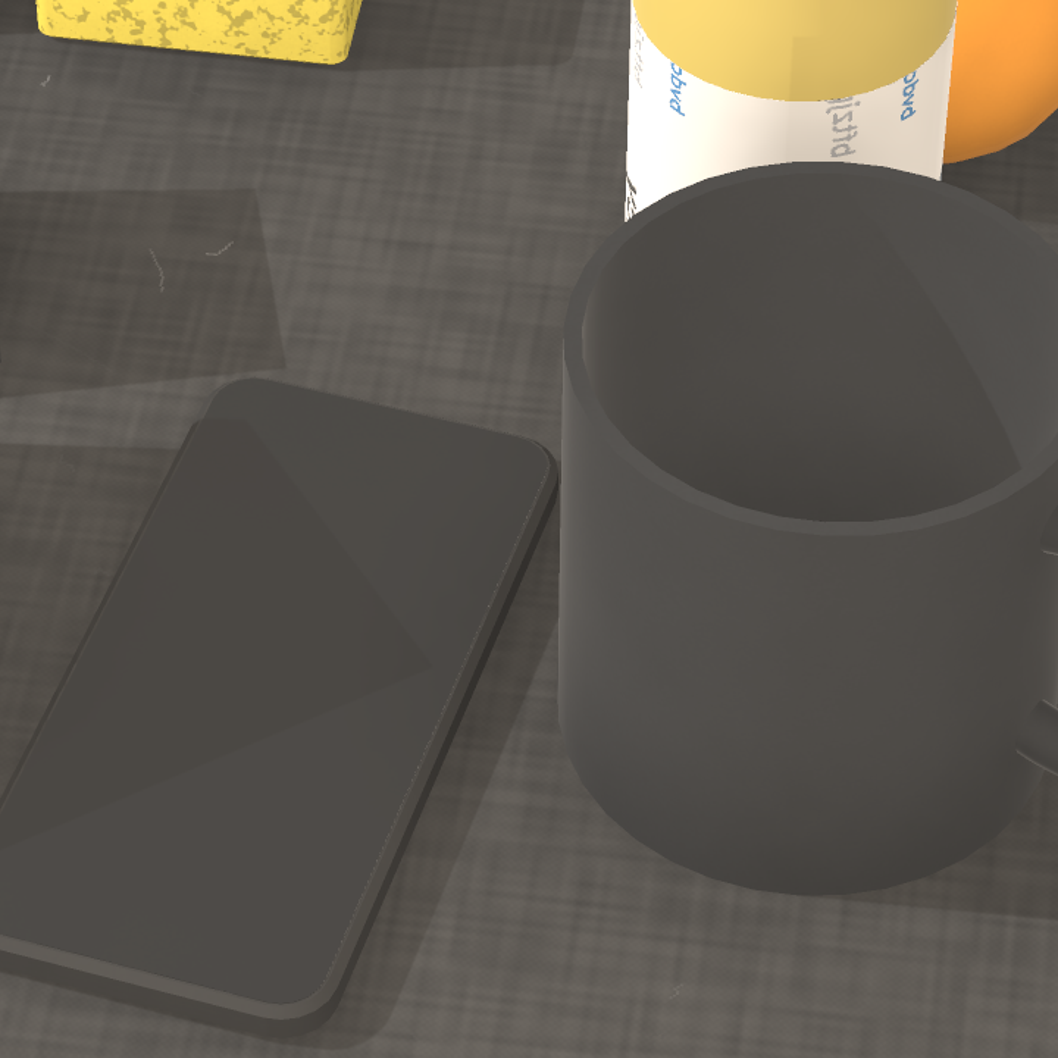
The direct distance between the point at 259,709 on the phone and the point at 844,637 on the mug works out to 11.8 centimetres.
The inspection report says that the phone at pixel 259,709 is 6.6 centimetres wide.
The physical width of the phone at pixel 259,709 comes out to 6.6 centimetres.
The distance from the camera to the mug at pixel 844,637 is 71.8 centimetres.
